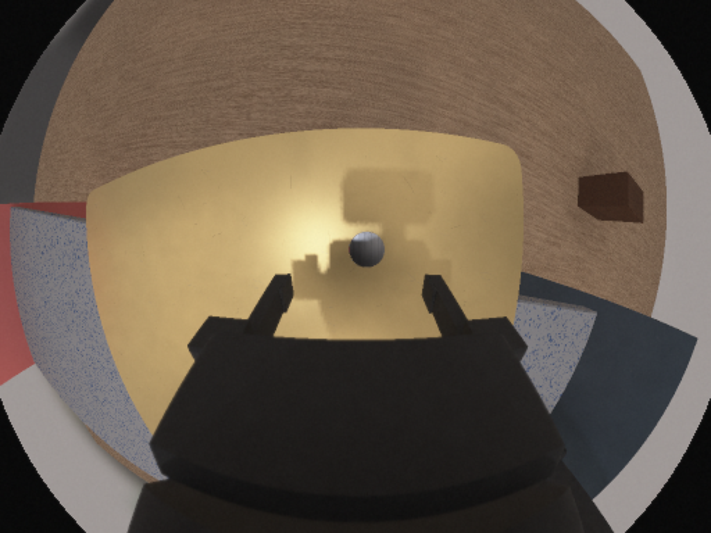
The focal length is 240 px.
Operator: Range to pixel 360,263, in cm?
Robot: About 15.2 cm
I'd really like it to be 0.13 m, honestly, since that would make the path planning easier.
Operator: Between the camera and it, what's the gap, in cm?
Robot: About 15.2 cm
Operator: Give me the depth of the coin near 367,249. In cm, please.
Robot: About 15.1 cm
